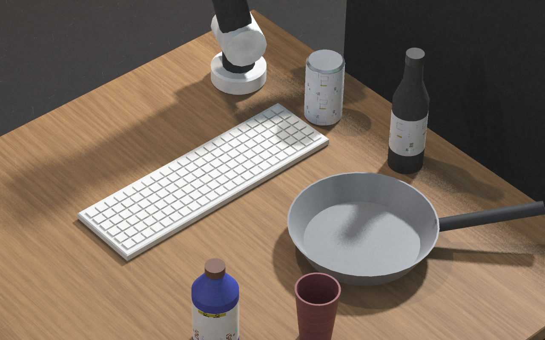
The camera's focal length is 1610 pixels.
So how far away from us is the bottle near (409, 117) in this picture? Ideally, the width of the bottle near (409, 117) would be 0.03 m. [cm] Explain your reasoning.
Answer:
Actual size ≈ 5.9 cm
Edges: (392, 109), (428, 112)
Size in pixels = √((428 - 392)² + (112 - 109)²) = 36 px
Distance from the camera = focal length × actual size / size in pixels = 1610 × 5.9 / 36 = 263.9 cm
